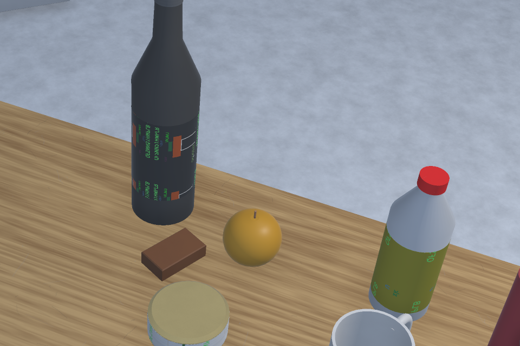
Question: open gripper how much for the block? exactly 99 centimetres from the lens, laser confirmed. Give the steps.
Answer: Distance from the camera = 99.0 cm (from the question)
Edge pixels: (164, 239), (182, 269)
Apparent size = sqrt((182 - 164)^2 + (269 - 239)^2) = 35 px
Focal length: about 870 px
Physical size = distance from the camera * apparent size / focal length = 99.0 * 35 / 870 = 4.0 cm
